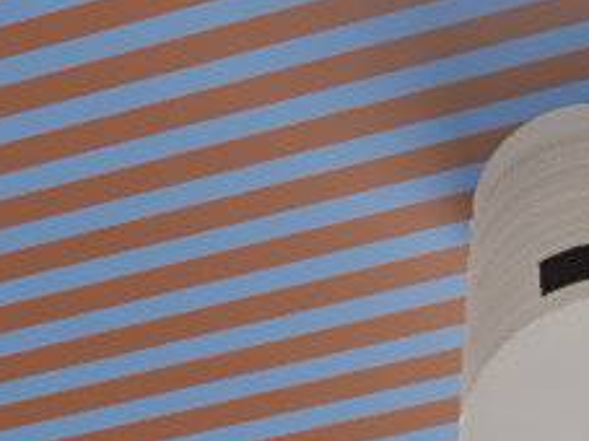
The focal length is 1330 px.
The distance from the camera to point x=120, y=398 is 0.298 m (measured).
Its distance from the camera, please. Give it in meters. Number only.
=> 0.298
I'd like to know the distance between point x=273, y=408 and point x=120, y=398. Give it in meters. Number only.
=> 0.034
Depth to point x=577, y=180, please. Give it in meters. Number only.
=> 0.219
